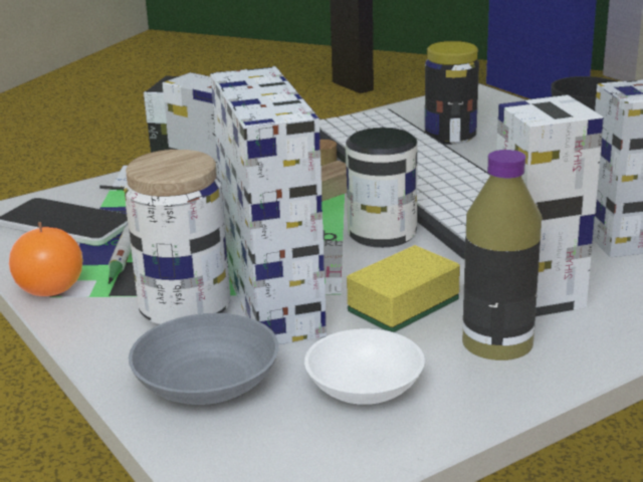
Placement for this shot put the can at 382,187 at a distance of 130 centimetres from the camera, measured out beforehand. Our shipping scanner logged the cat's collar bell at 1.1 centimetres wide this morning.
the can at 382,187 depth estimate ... 130 centimetres
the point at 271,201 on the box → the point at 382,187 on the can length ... 27.5 centimetres
